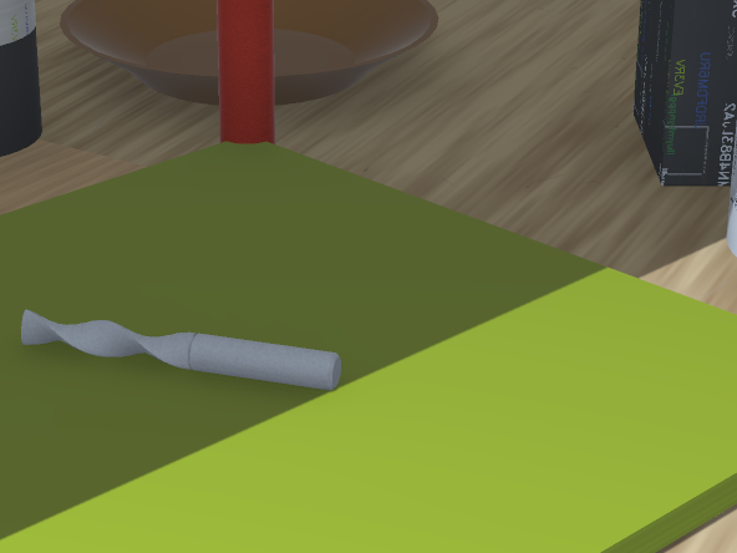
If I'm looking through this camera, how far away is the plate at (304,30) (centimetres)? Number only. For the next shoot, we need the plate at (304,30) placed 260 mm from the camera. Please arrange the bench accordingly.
86
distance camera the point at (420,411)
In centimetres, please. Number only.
53.8
